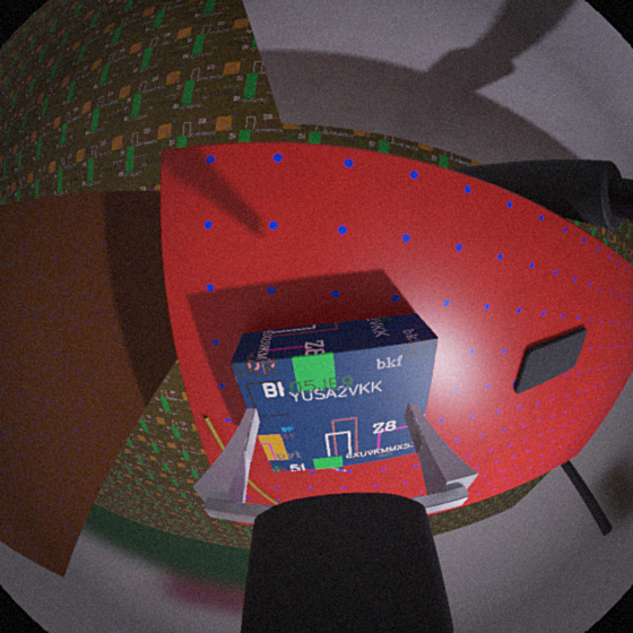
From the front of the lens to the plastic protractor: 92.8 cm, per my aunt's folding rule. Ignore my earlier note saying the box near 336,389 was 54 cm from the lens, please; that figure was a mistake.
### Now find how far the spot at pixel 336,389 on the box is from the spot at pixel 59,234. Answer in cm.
The segment joining the spot at pixel 336,389 on the box and the spot at pixel 59,234 has a length of 55.2 cm.

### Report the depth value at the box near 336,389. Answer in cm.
The camera is separated from the box near 336,389 by 18.1 cm.

